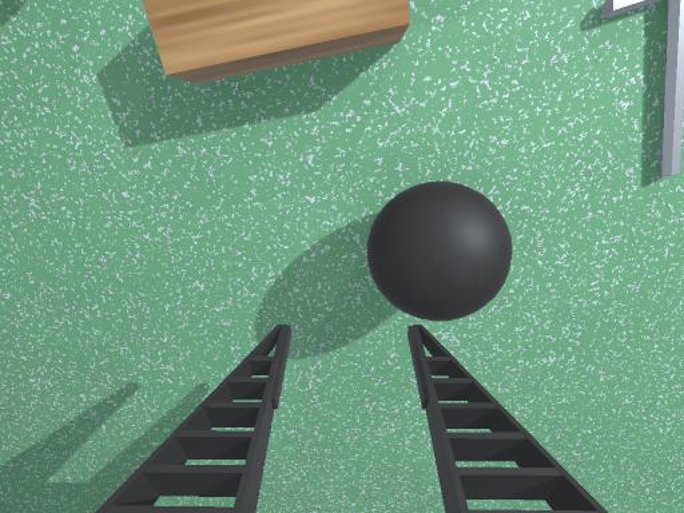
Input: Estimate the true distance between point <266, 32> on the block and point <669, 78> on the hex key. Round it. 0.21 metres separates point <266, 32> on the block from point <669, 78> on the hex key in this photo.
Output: Straight line: 0.21 metres.
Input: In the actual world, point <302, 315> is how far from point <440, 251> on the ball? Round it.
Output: Straight line: 0.13 metres.
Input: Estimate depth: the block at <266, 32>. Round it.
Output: The depth is 0.15 metres.
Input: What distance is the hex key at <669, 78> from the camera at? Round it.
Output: That's 0.18 metres.
